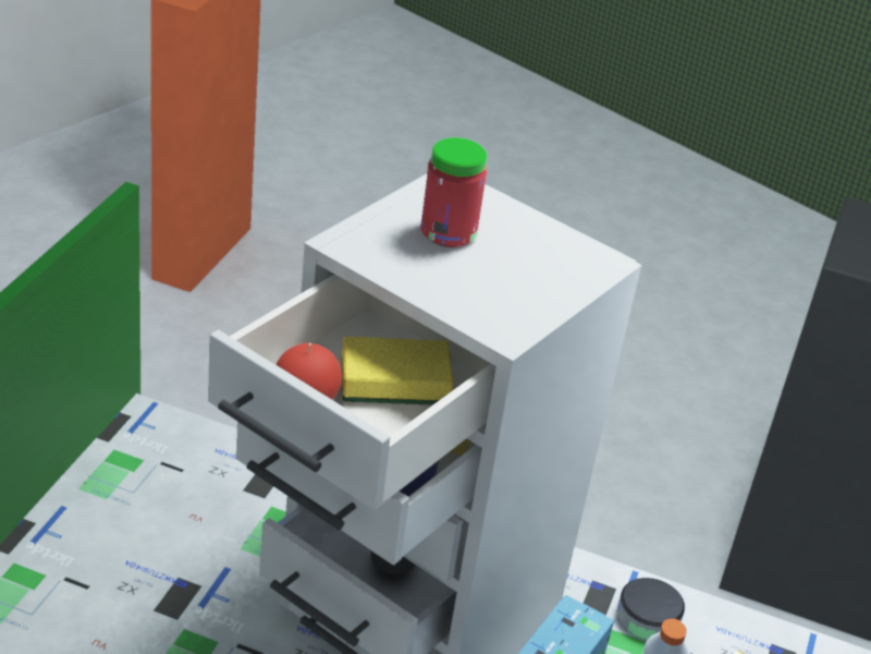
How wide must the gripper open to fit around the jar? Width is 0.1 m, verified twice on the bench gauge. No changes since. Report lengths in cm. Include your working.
Real span = 10.0 cm (given)
No estimate is needed, so the answer is 10.0 cm.
